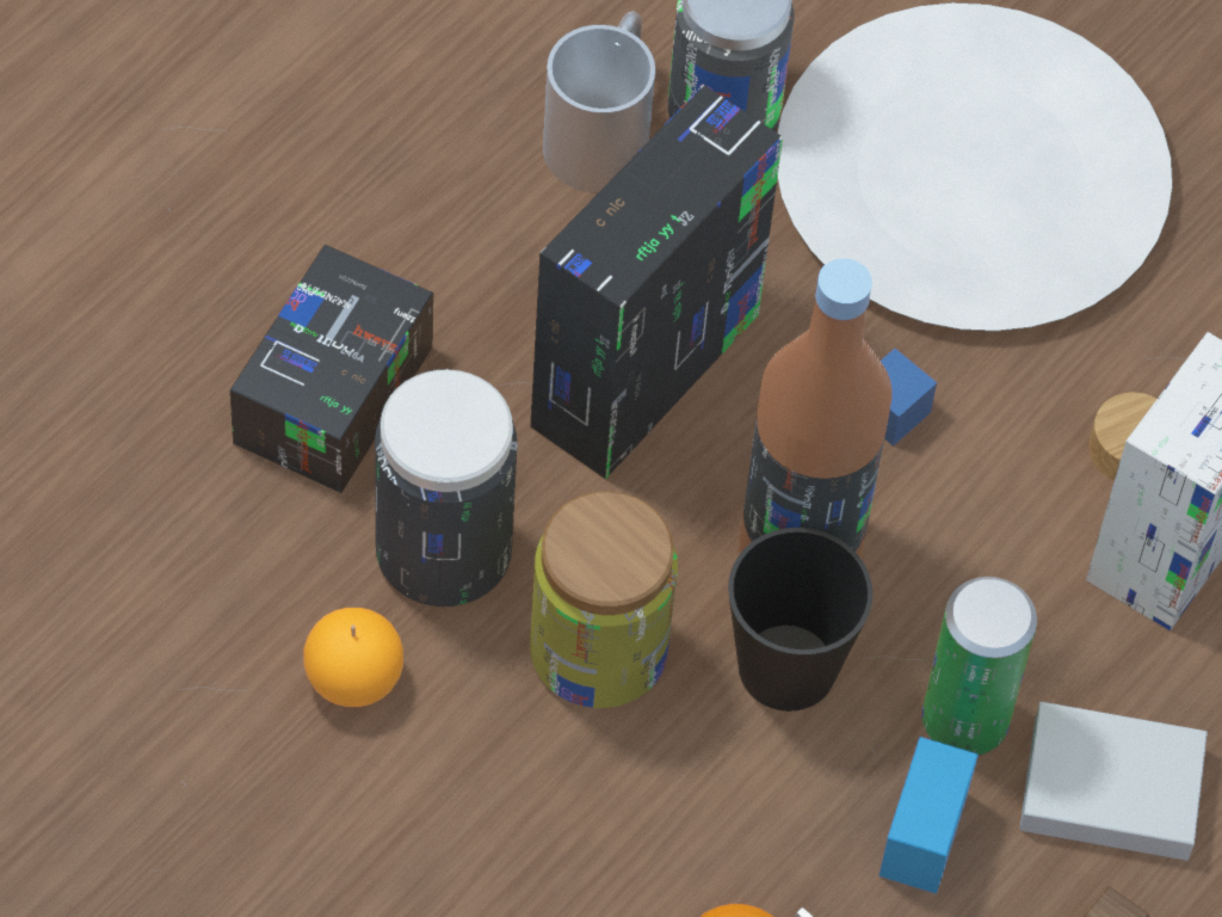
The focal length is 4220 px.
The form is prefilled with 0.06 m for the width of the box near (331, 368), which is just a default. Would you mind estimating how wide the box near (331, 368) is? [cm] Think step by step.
Depth ≈ 259.5 cm
Opposite edges: (270, 329), (385, 401)
Apparent span = √((385 - 270)² + (401 - 329)²) = 136 px
Actual span = depth · apparent span / focal length = 259.5 · 136 / 4220 = 8.4 cm
